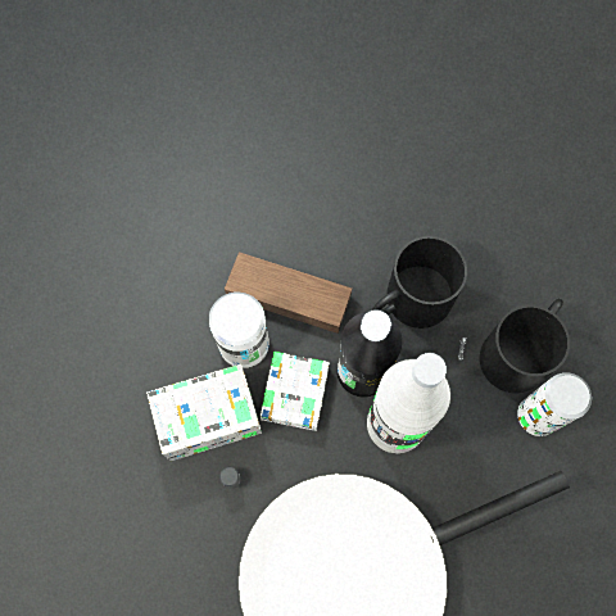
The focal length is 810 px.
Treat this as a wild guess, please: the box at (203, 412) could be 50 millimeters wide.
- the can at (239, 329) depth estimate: 950 millimeters
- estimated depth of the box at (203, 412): 977 millimeters
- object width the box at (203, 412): 118 millimeters
